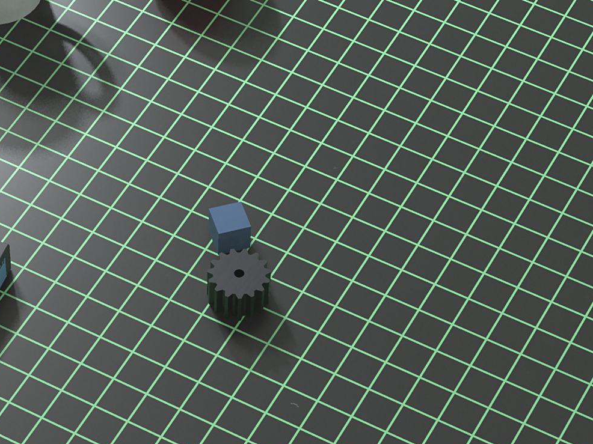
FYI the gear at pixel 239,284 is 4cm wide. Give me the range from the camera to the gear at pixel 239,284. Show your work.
True size ≈ 4.0 cm (given)
Endpoints: (207, 282), (269, 286)
Size in the image = sqrt((269 - 207)^2 + (286 - 282)^2) = 62 px
Focal length ≈ 2490 px
Depth = focal length * true size / size in the image = 2490 * 4.0 / 62 = 160.6 cm
